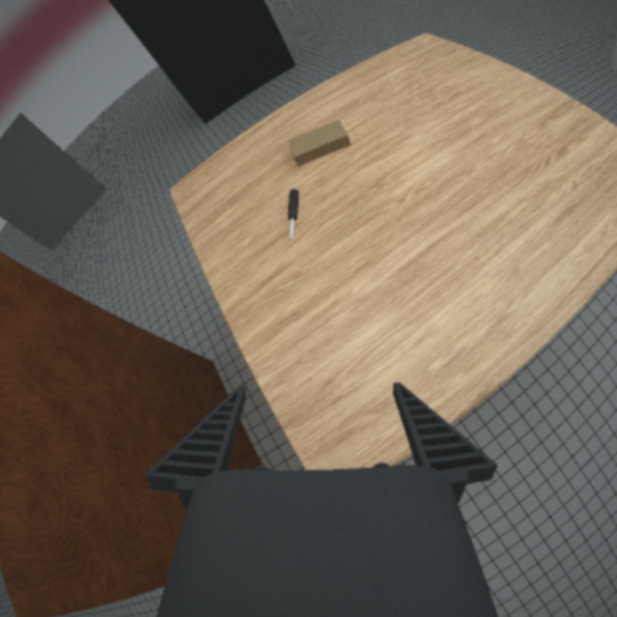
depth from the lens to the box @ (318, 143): 19.6 inches.
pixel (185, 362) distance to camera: 40.2 inches.
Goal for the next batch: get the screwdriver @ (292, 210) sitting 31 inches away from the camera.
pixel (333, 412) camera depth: 14 inches.
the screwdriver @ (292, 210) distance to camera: 18.5 inches.
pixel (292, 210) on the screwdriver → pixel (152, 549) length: 23.4 inches.
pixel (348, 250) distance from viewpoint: 16.8 inches.
